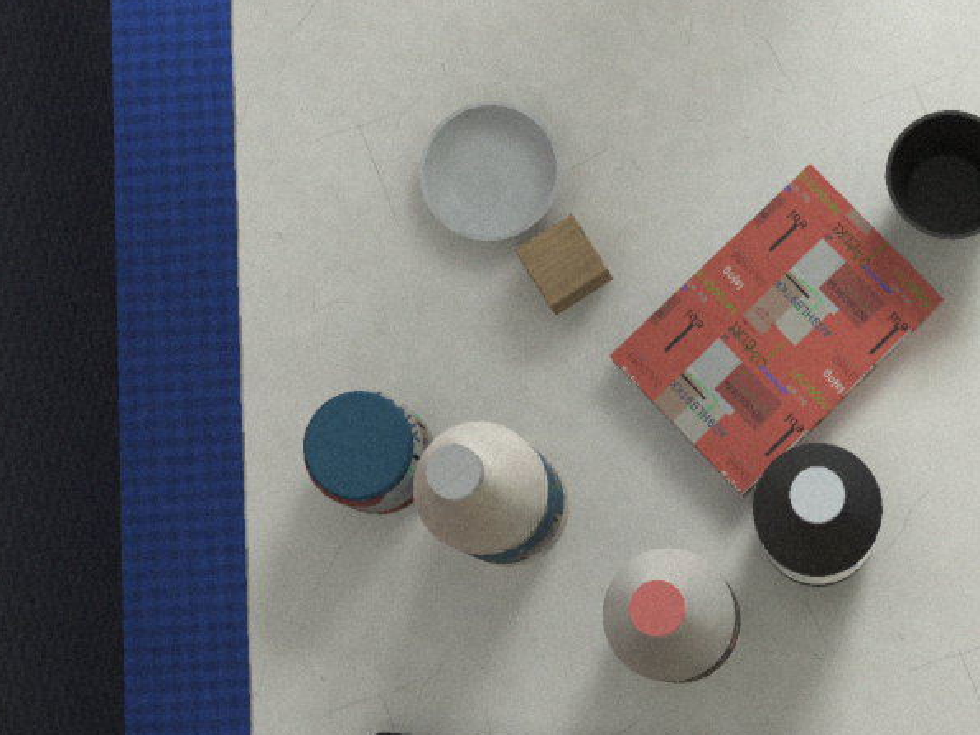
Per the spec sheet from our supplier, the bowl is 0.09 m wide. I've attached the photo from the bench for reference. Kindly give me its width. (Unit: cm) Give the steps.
Actual span ≈ 9.0 cm (your figure)
There's nothing to calculate: the width is 9.0 cm.
